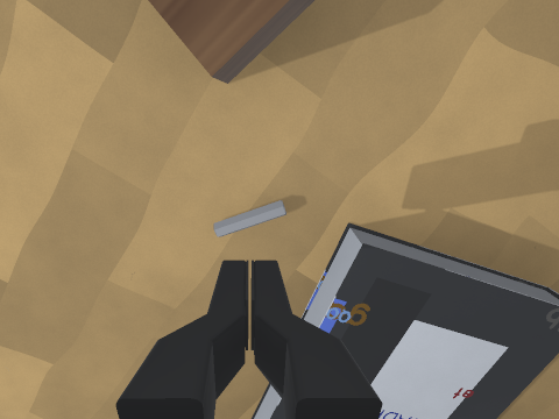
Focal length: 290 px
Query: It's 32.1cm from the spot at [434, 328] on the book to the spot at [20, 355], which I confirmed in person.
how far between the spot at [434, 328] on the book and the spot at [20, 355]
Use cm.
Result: 32.1cm
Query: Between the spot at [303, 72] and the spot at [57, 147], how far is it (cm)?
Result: Approx. 15.6cm
